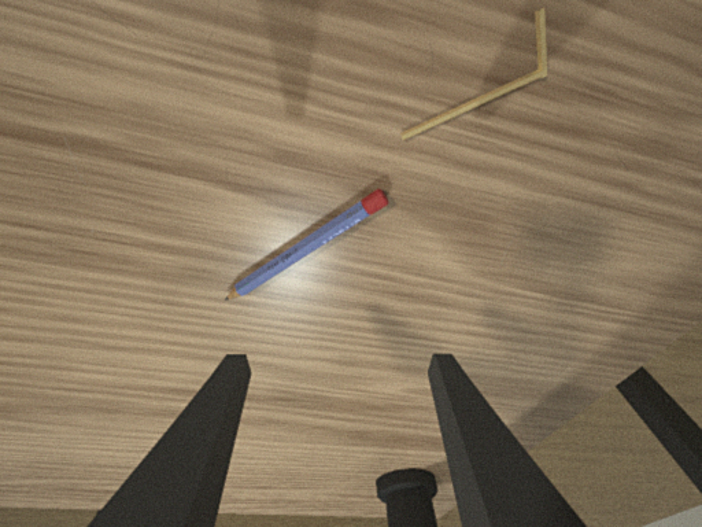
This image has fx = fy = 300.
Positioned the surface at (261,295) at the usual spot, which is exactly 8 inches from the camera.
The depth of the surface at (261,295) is 8 inches.
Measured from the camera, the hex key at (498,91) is 5 inches away.
